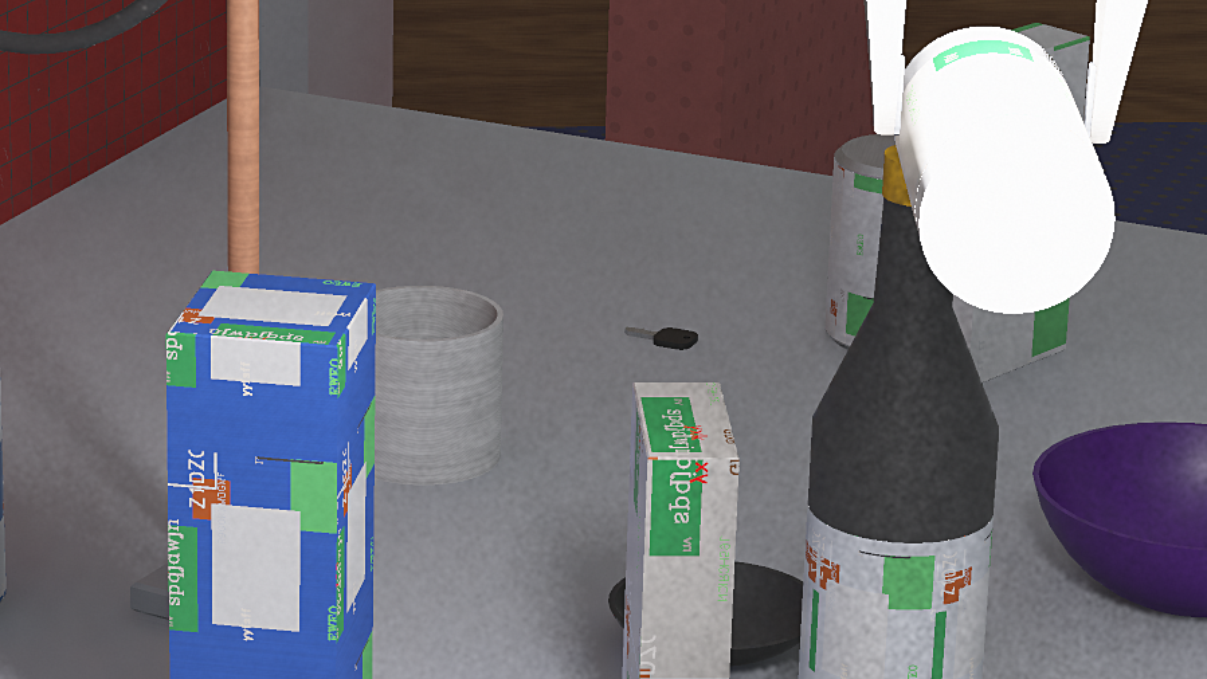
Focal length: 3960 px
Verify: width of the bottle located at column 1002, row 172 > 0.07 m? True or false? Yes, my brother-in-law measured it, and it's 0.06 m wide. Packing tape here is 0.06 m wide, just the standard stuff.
false
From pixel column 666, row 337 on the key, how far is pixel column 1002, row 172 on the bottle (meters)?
0.92 m
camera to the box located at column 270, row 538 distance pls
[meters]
1.6 m
